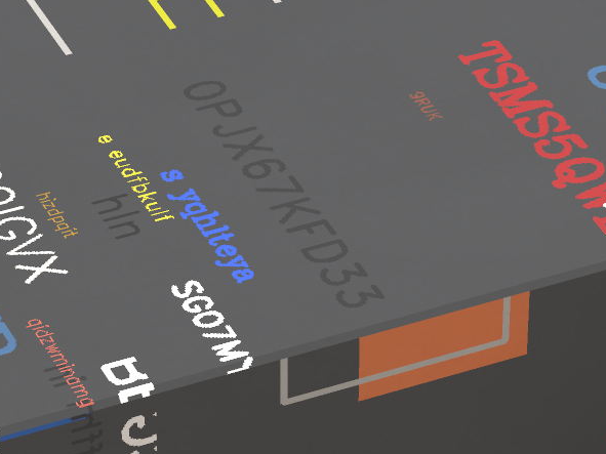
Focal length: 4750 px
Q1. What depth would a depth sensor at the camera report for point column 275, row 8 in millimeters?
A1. 646

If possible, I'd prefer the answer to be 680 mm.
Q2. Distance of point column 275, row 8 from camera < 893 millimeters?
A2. yes

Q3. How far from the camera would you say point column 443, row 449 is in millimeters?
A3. 606

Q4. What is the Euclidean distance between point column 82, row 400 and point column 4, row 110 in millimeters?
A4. 62

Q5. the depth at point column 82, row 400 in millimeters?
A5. 578

